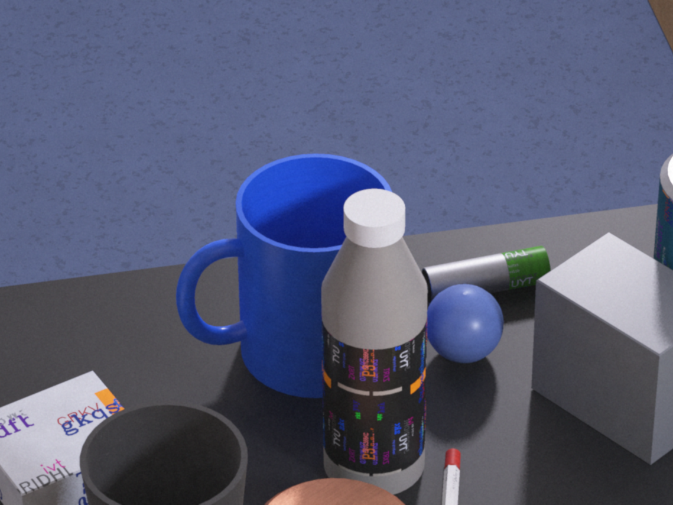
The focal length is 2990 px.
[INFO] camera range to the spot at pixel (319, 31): 3.47 meters.
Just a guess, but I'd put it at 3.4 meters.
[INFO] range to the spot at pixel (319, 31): 3.47 meters.
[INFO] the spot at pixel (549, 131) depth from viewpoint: 3.32 meters.
